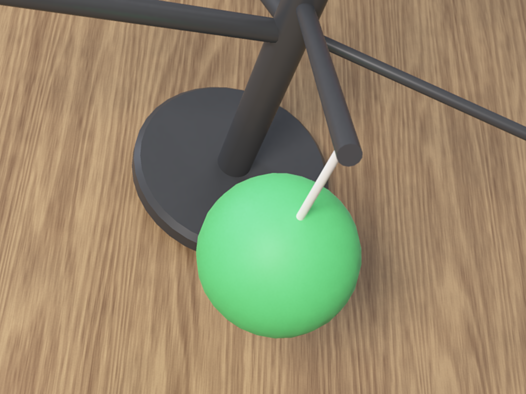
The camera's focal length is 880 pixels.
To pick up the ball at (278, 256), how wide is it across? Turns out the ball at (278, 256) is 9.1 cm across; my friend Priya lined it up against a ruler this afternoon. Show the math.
Real span ≈ 9.1 cm (given)
No estimate is needed, so the answer is 9.1 cm.
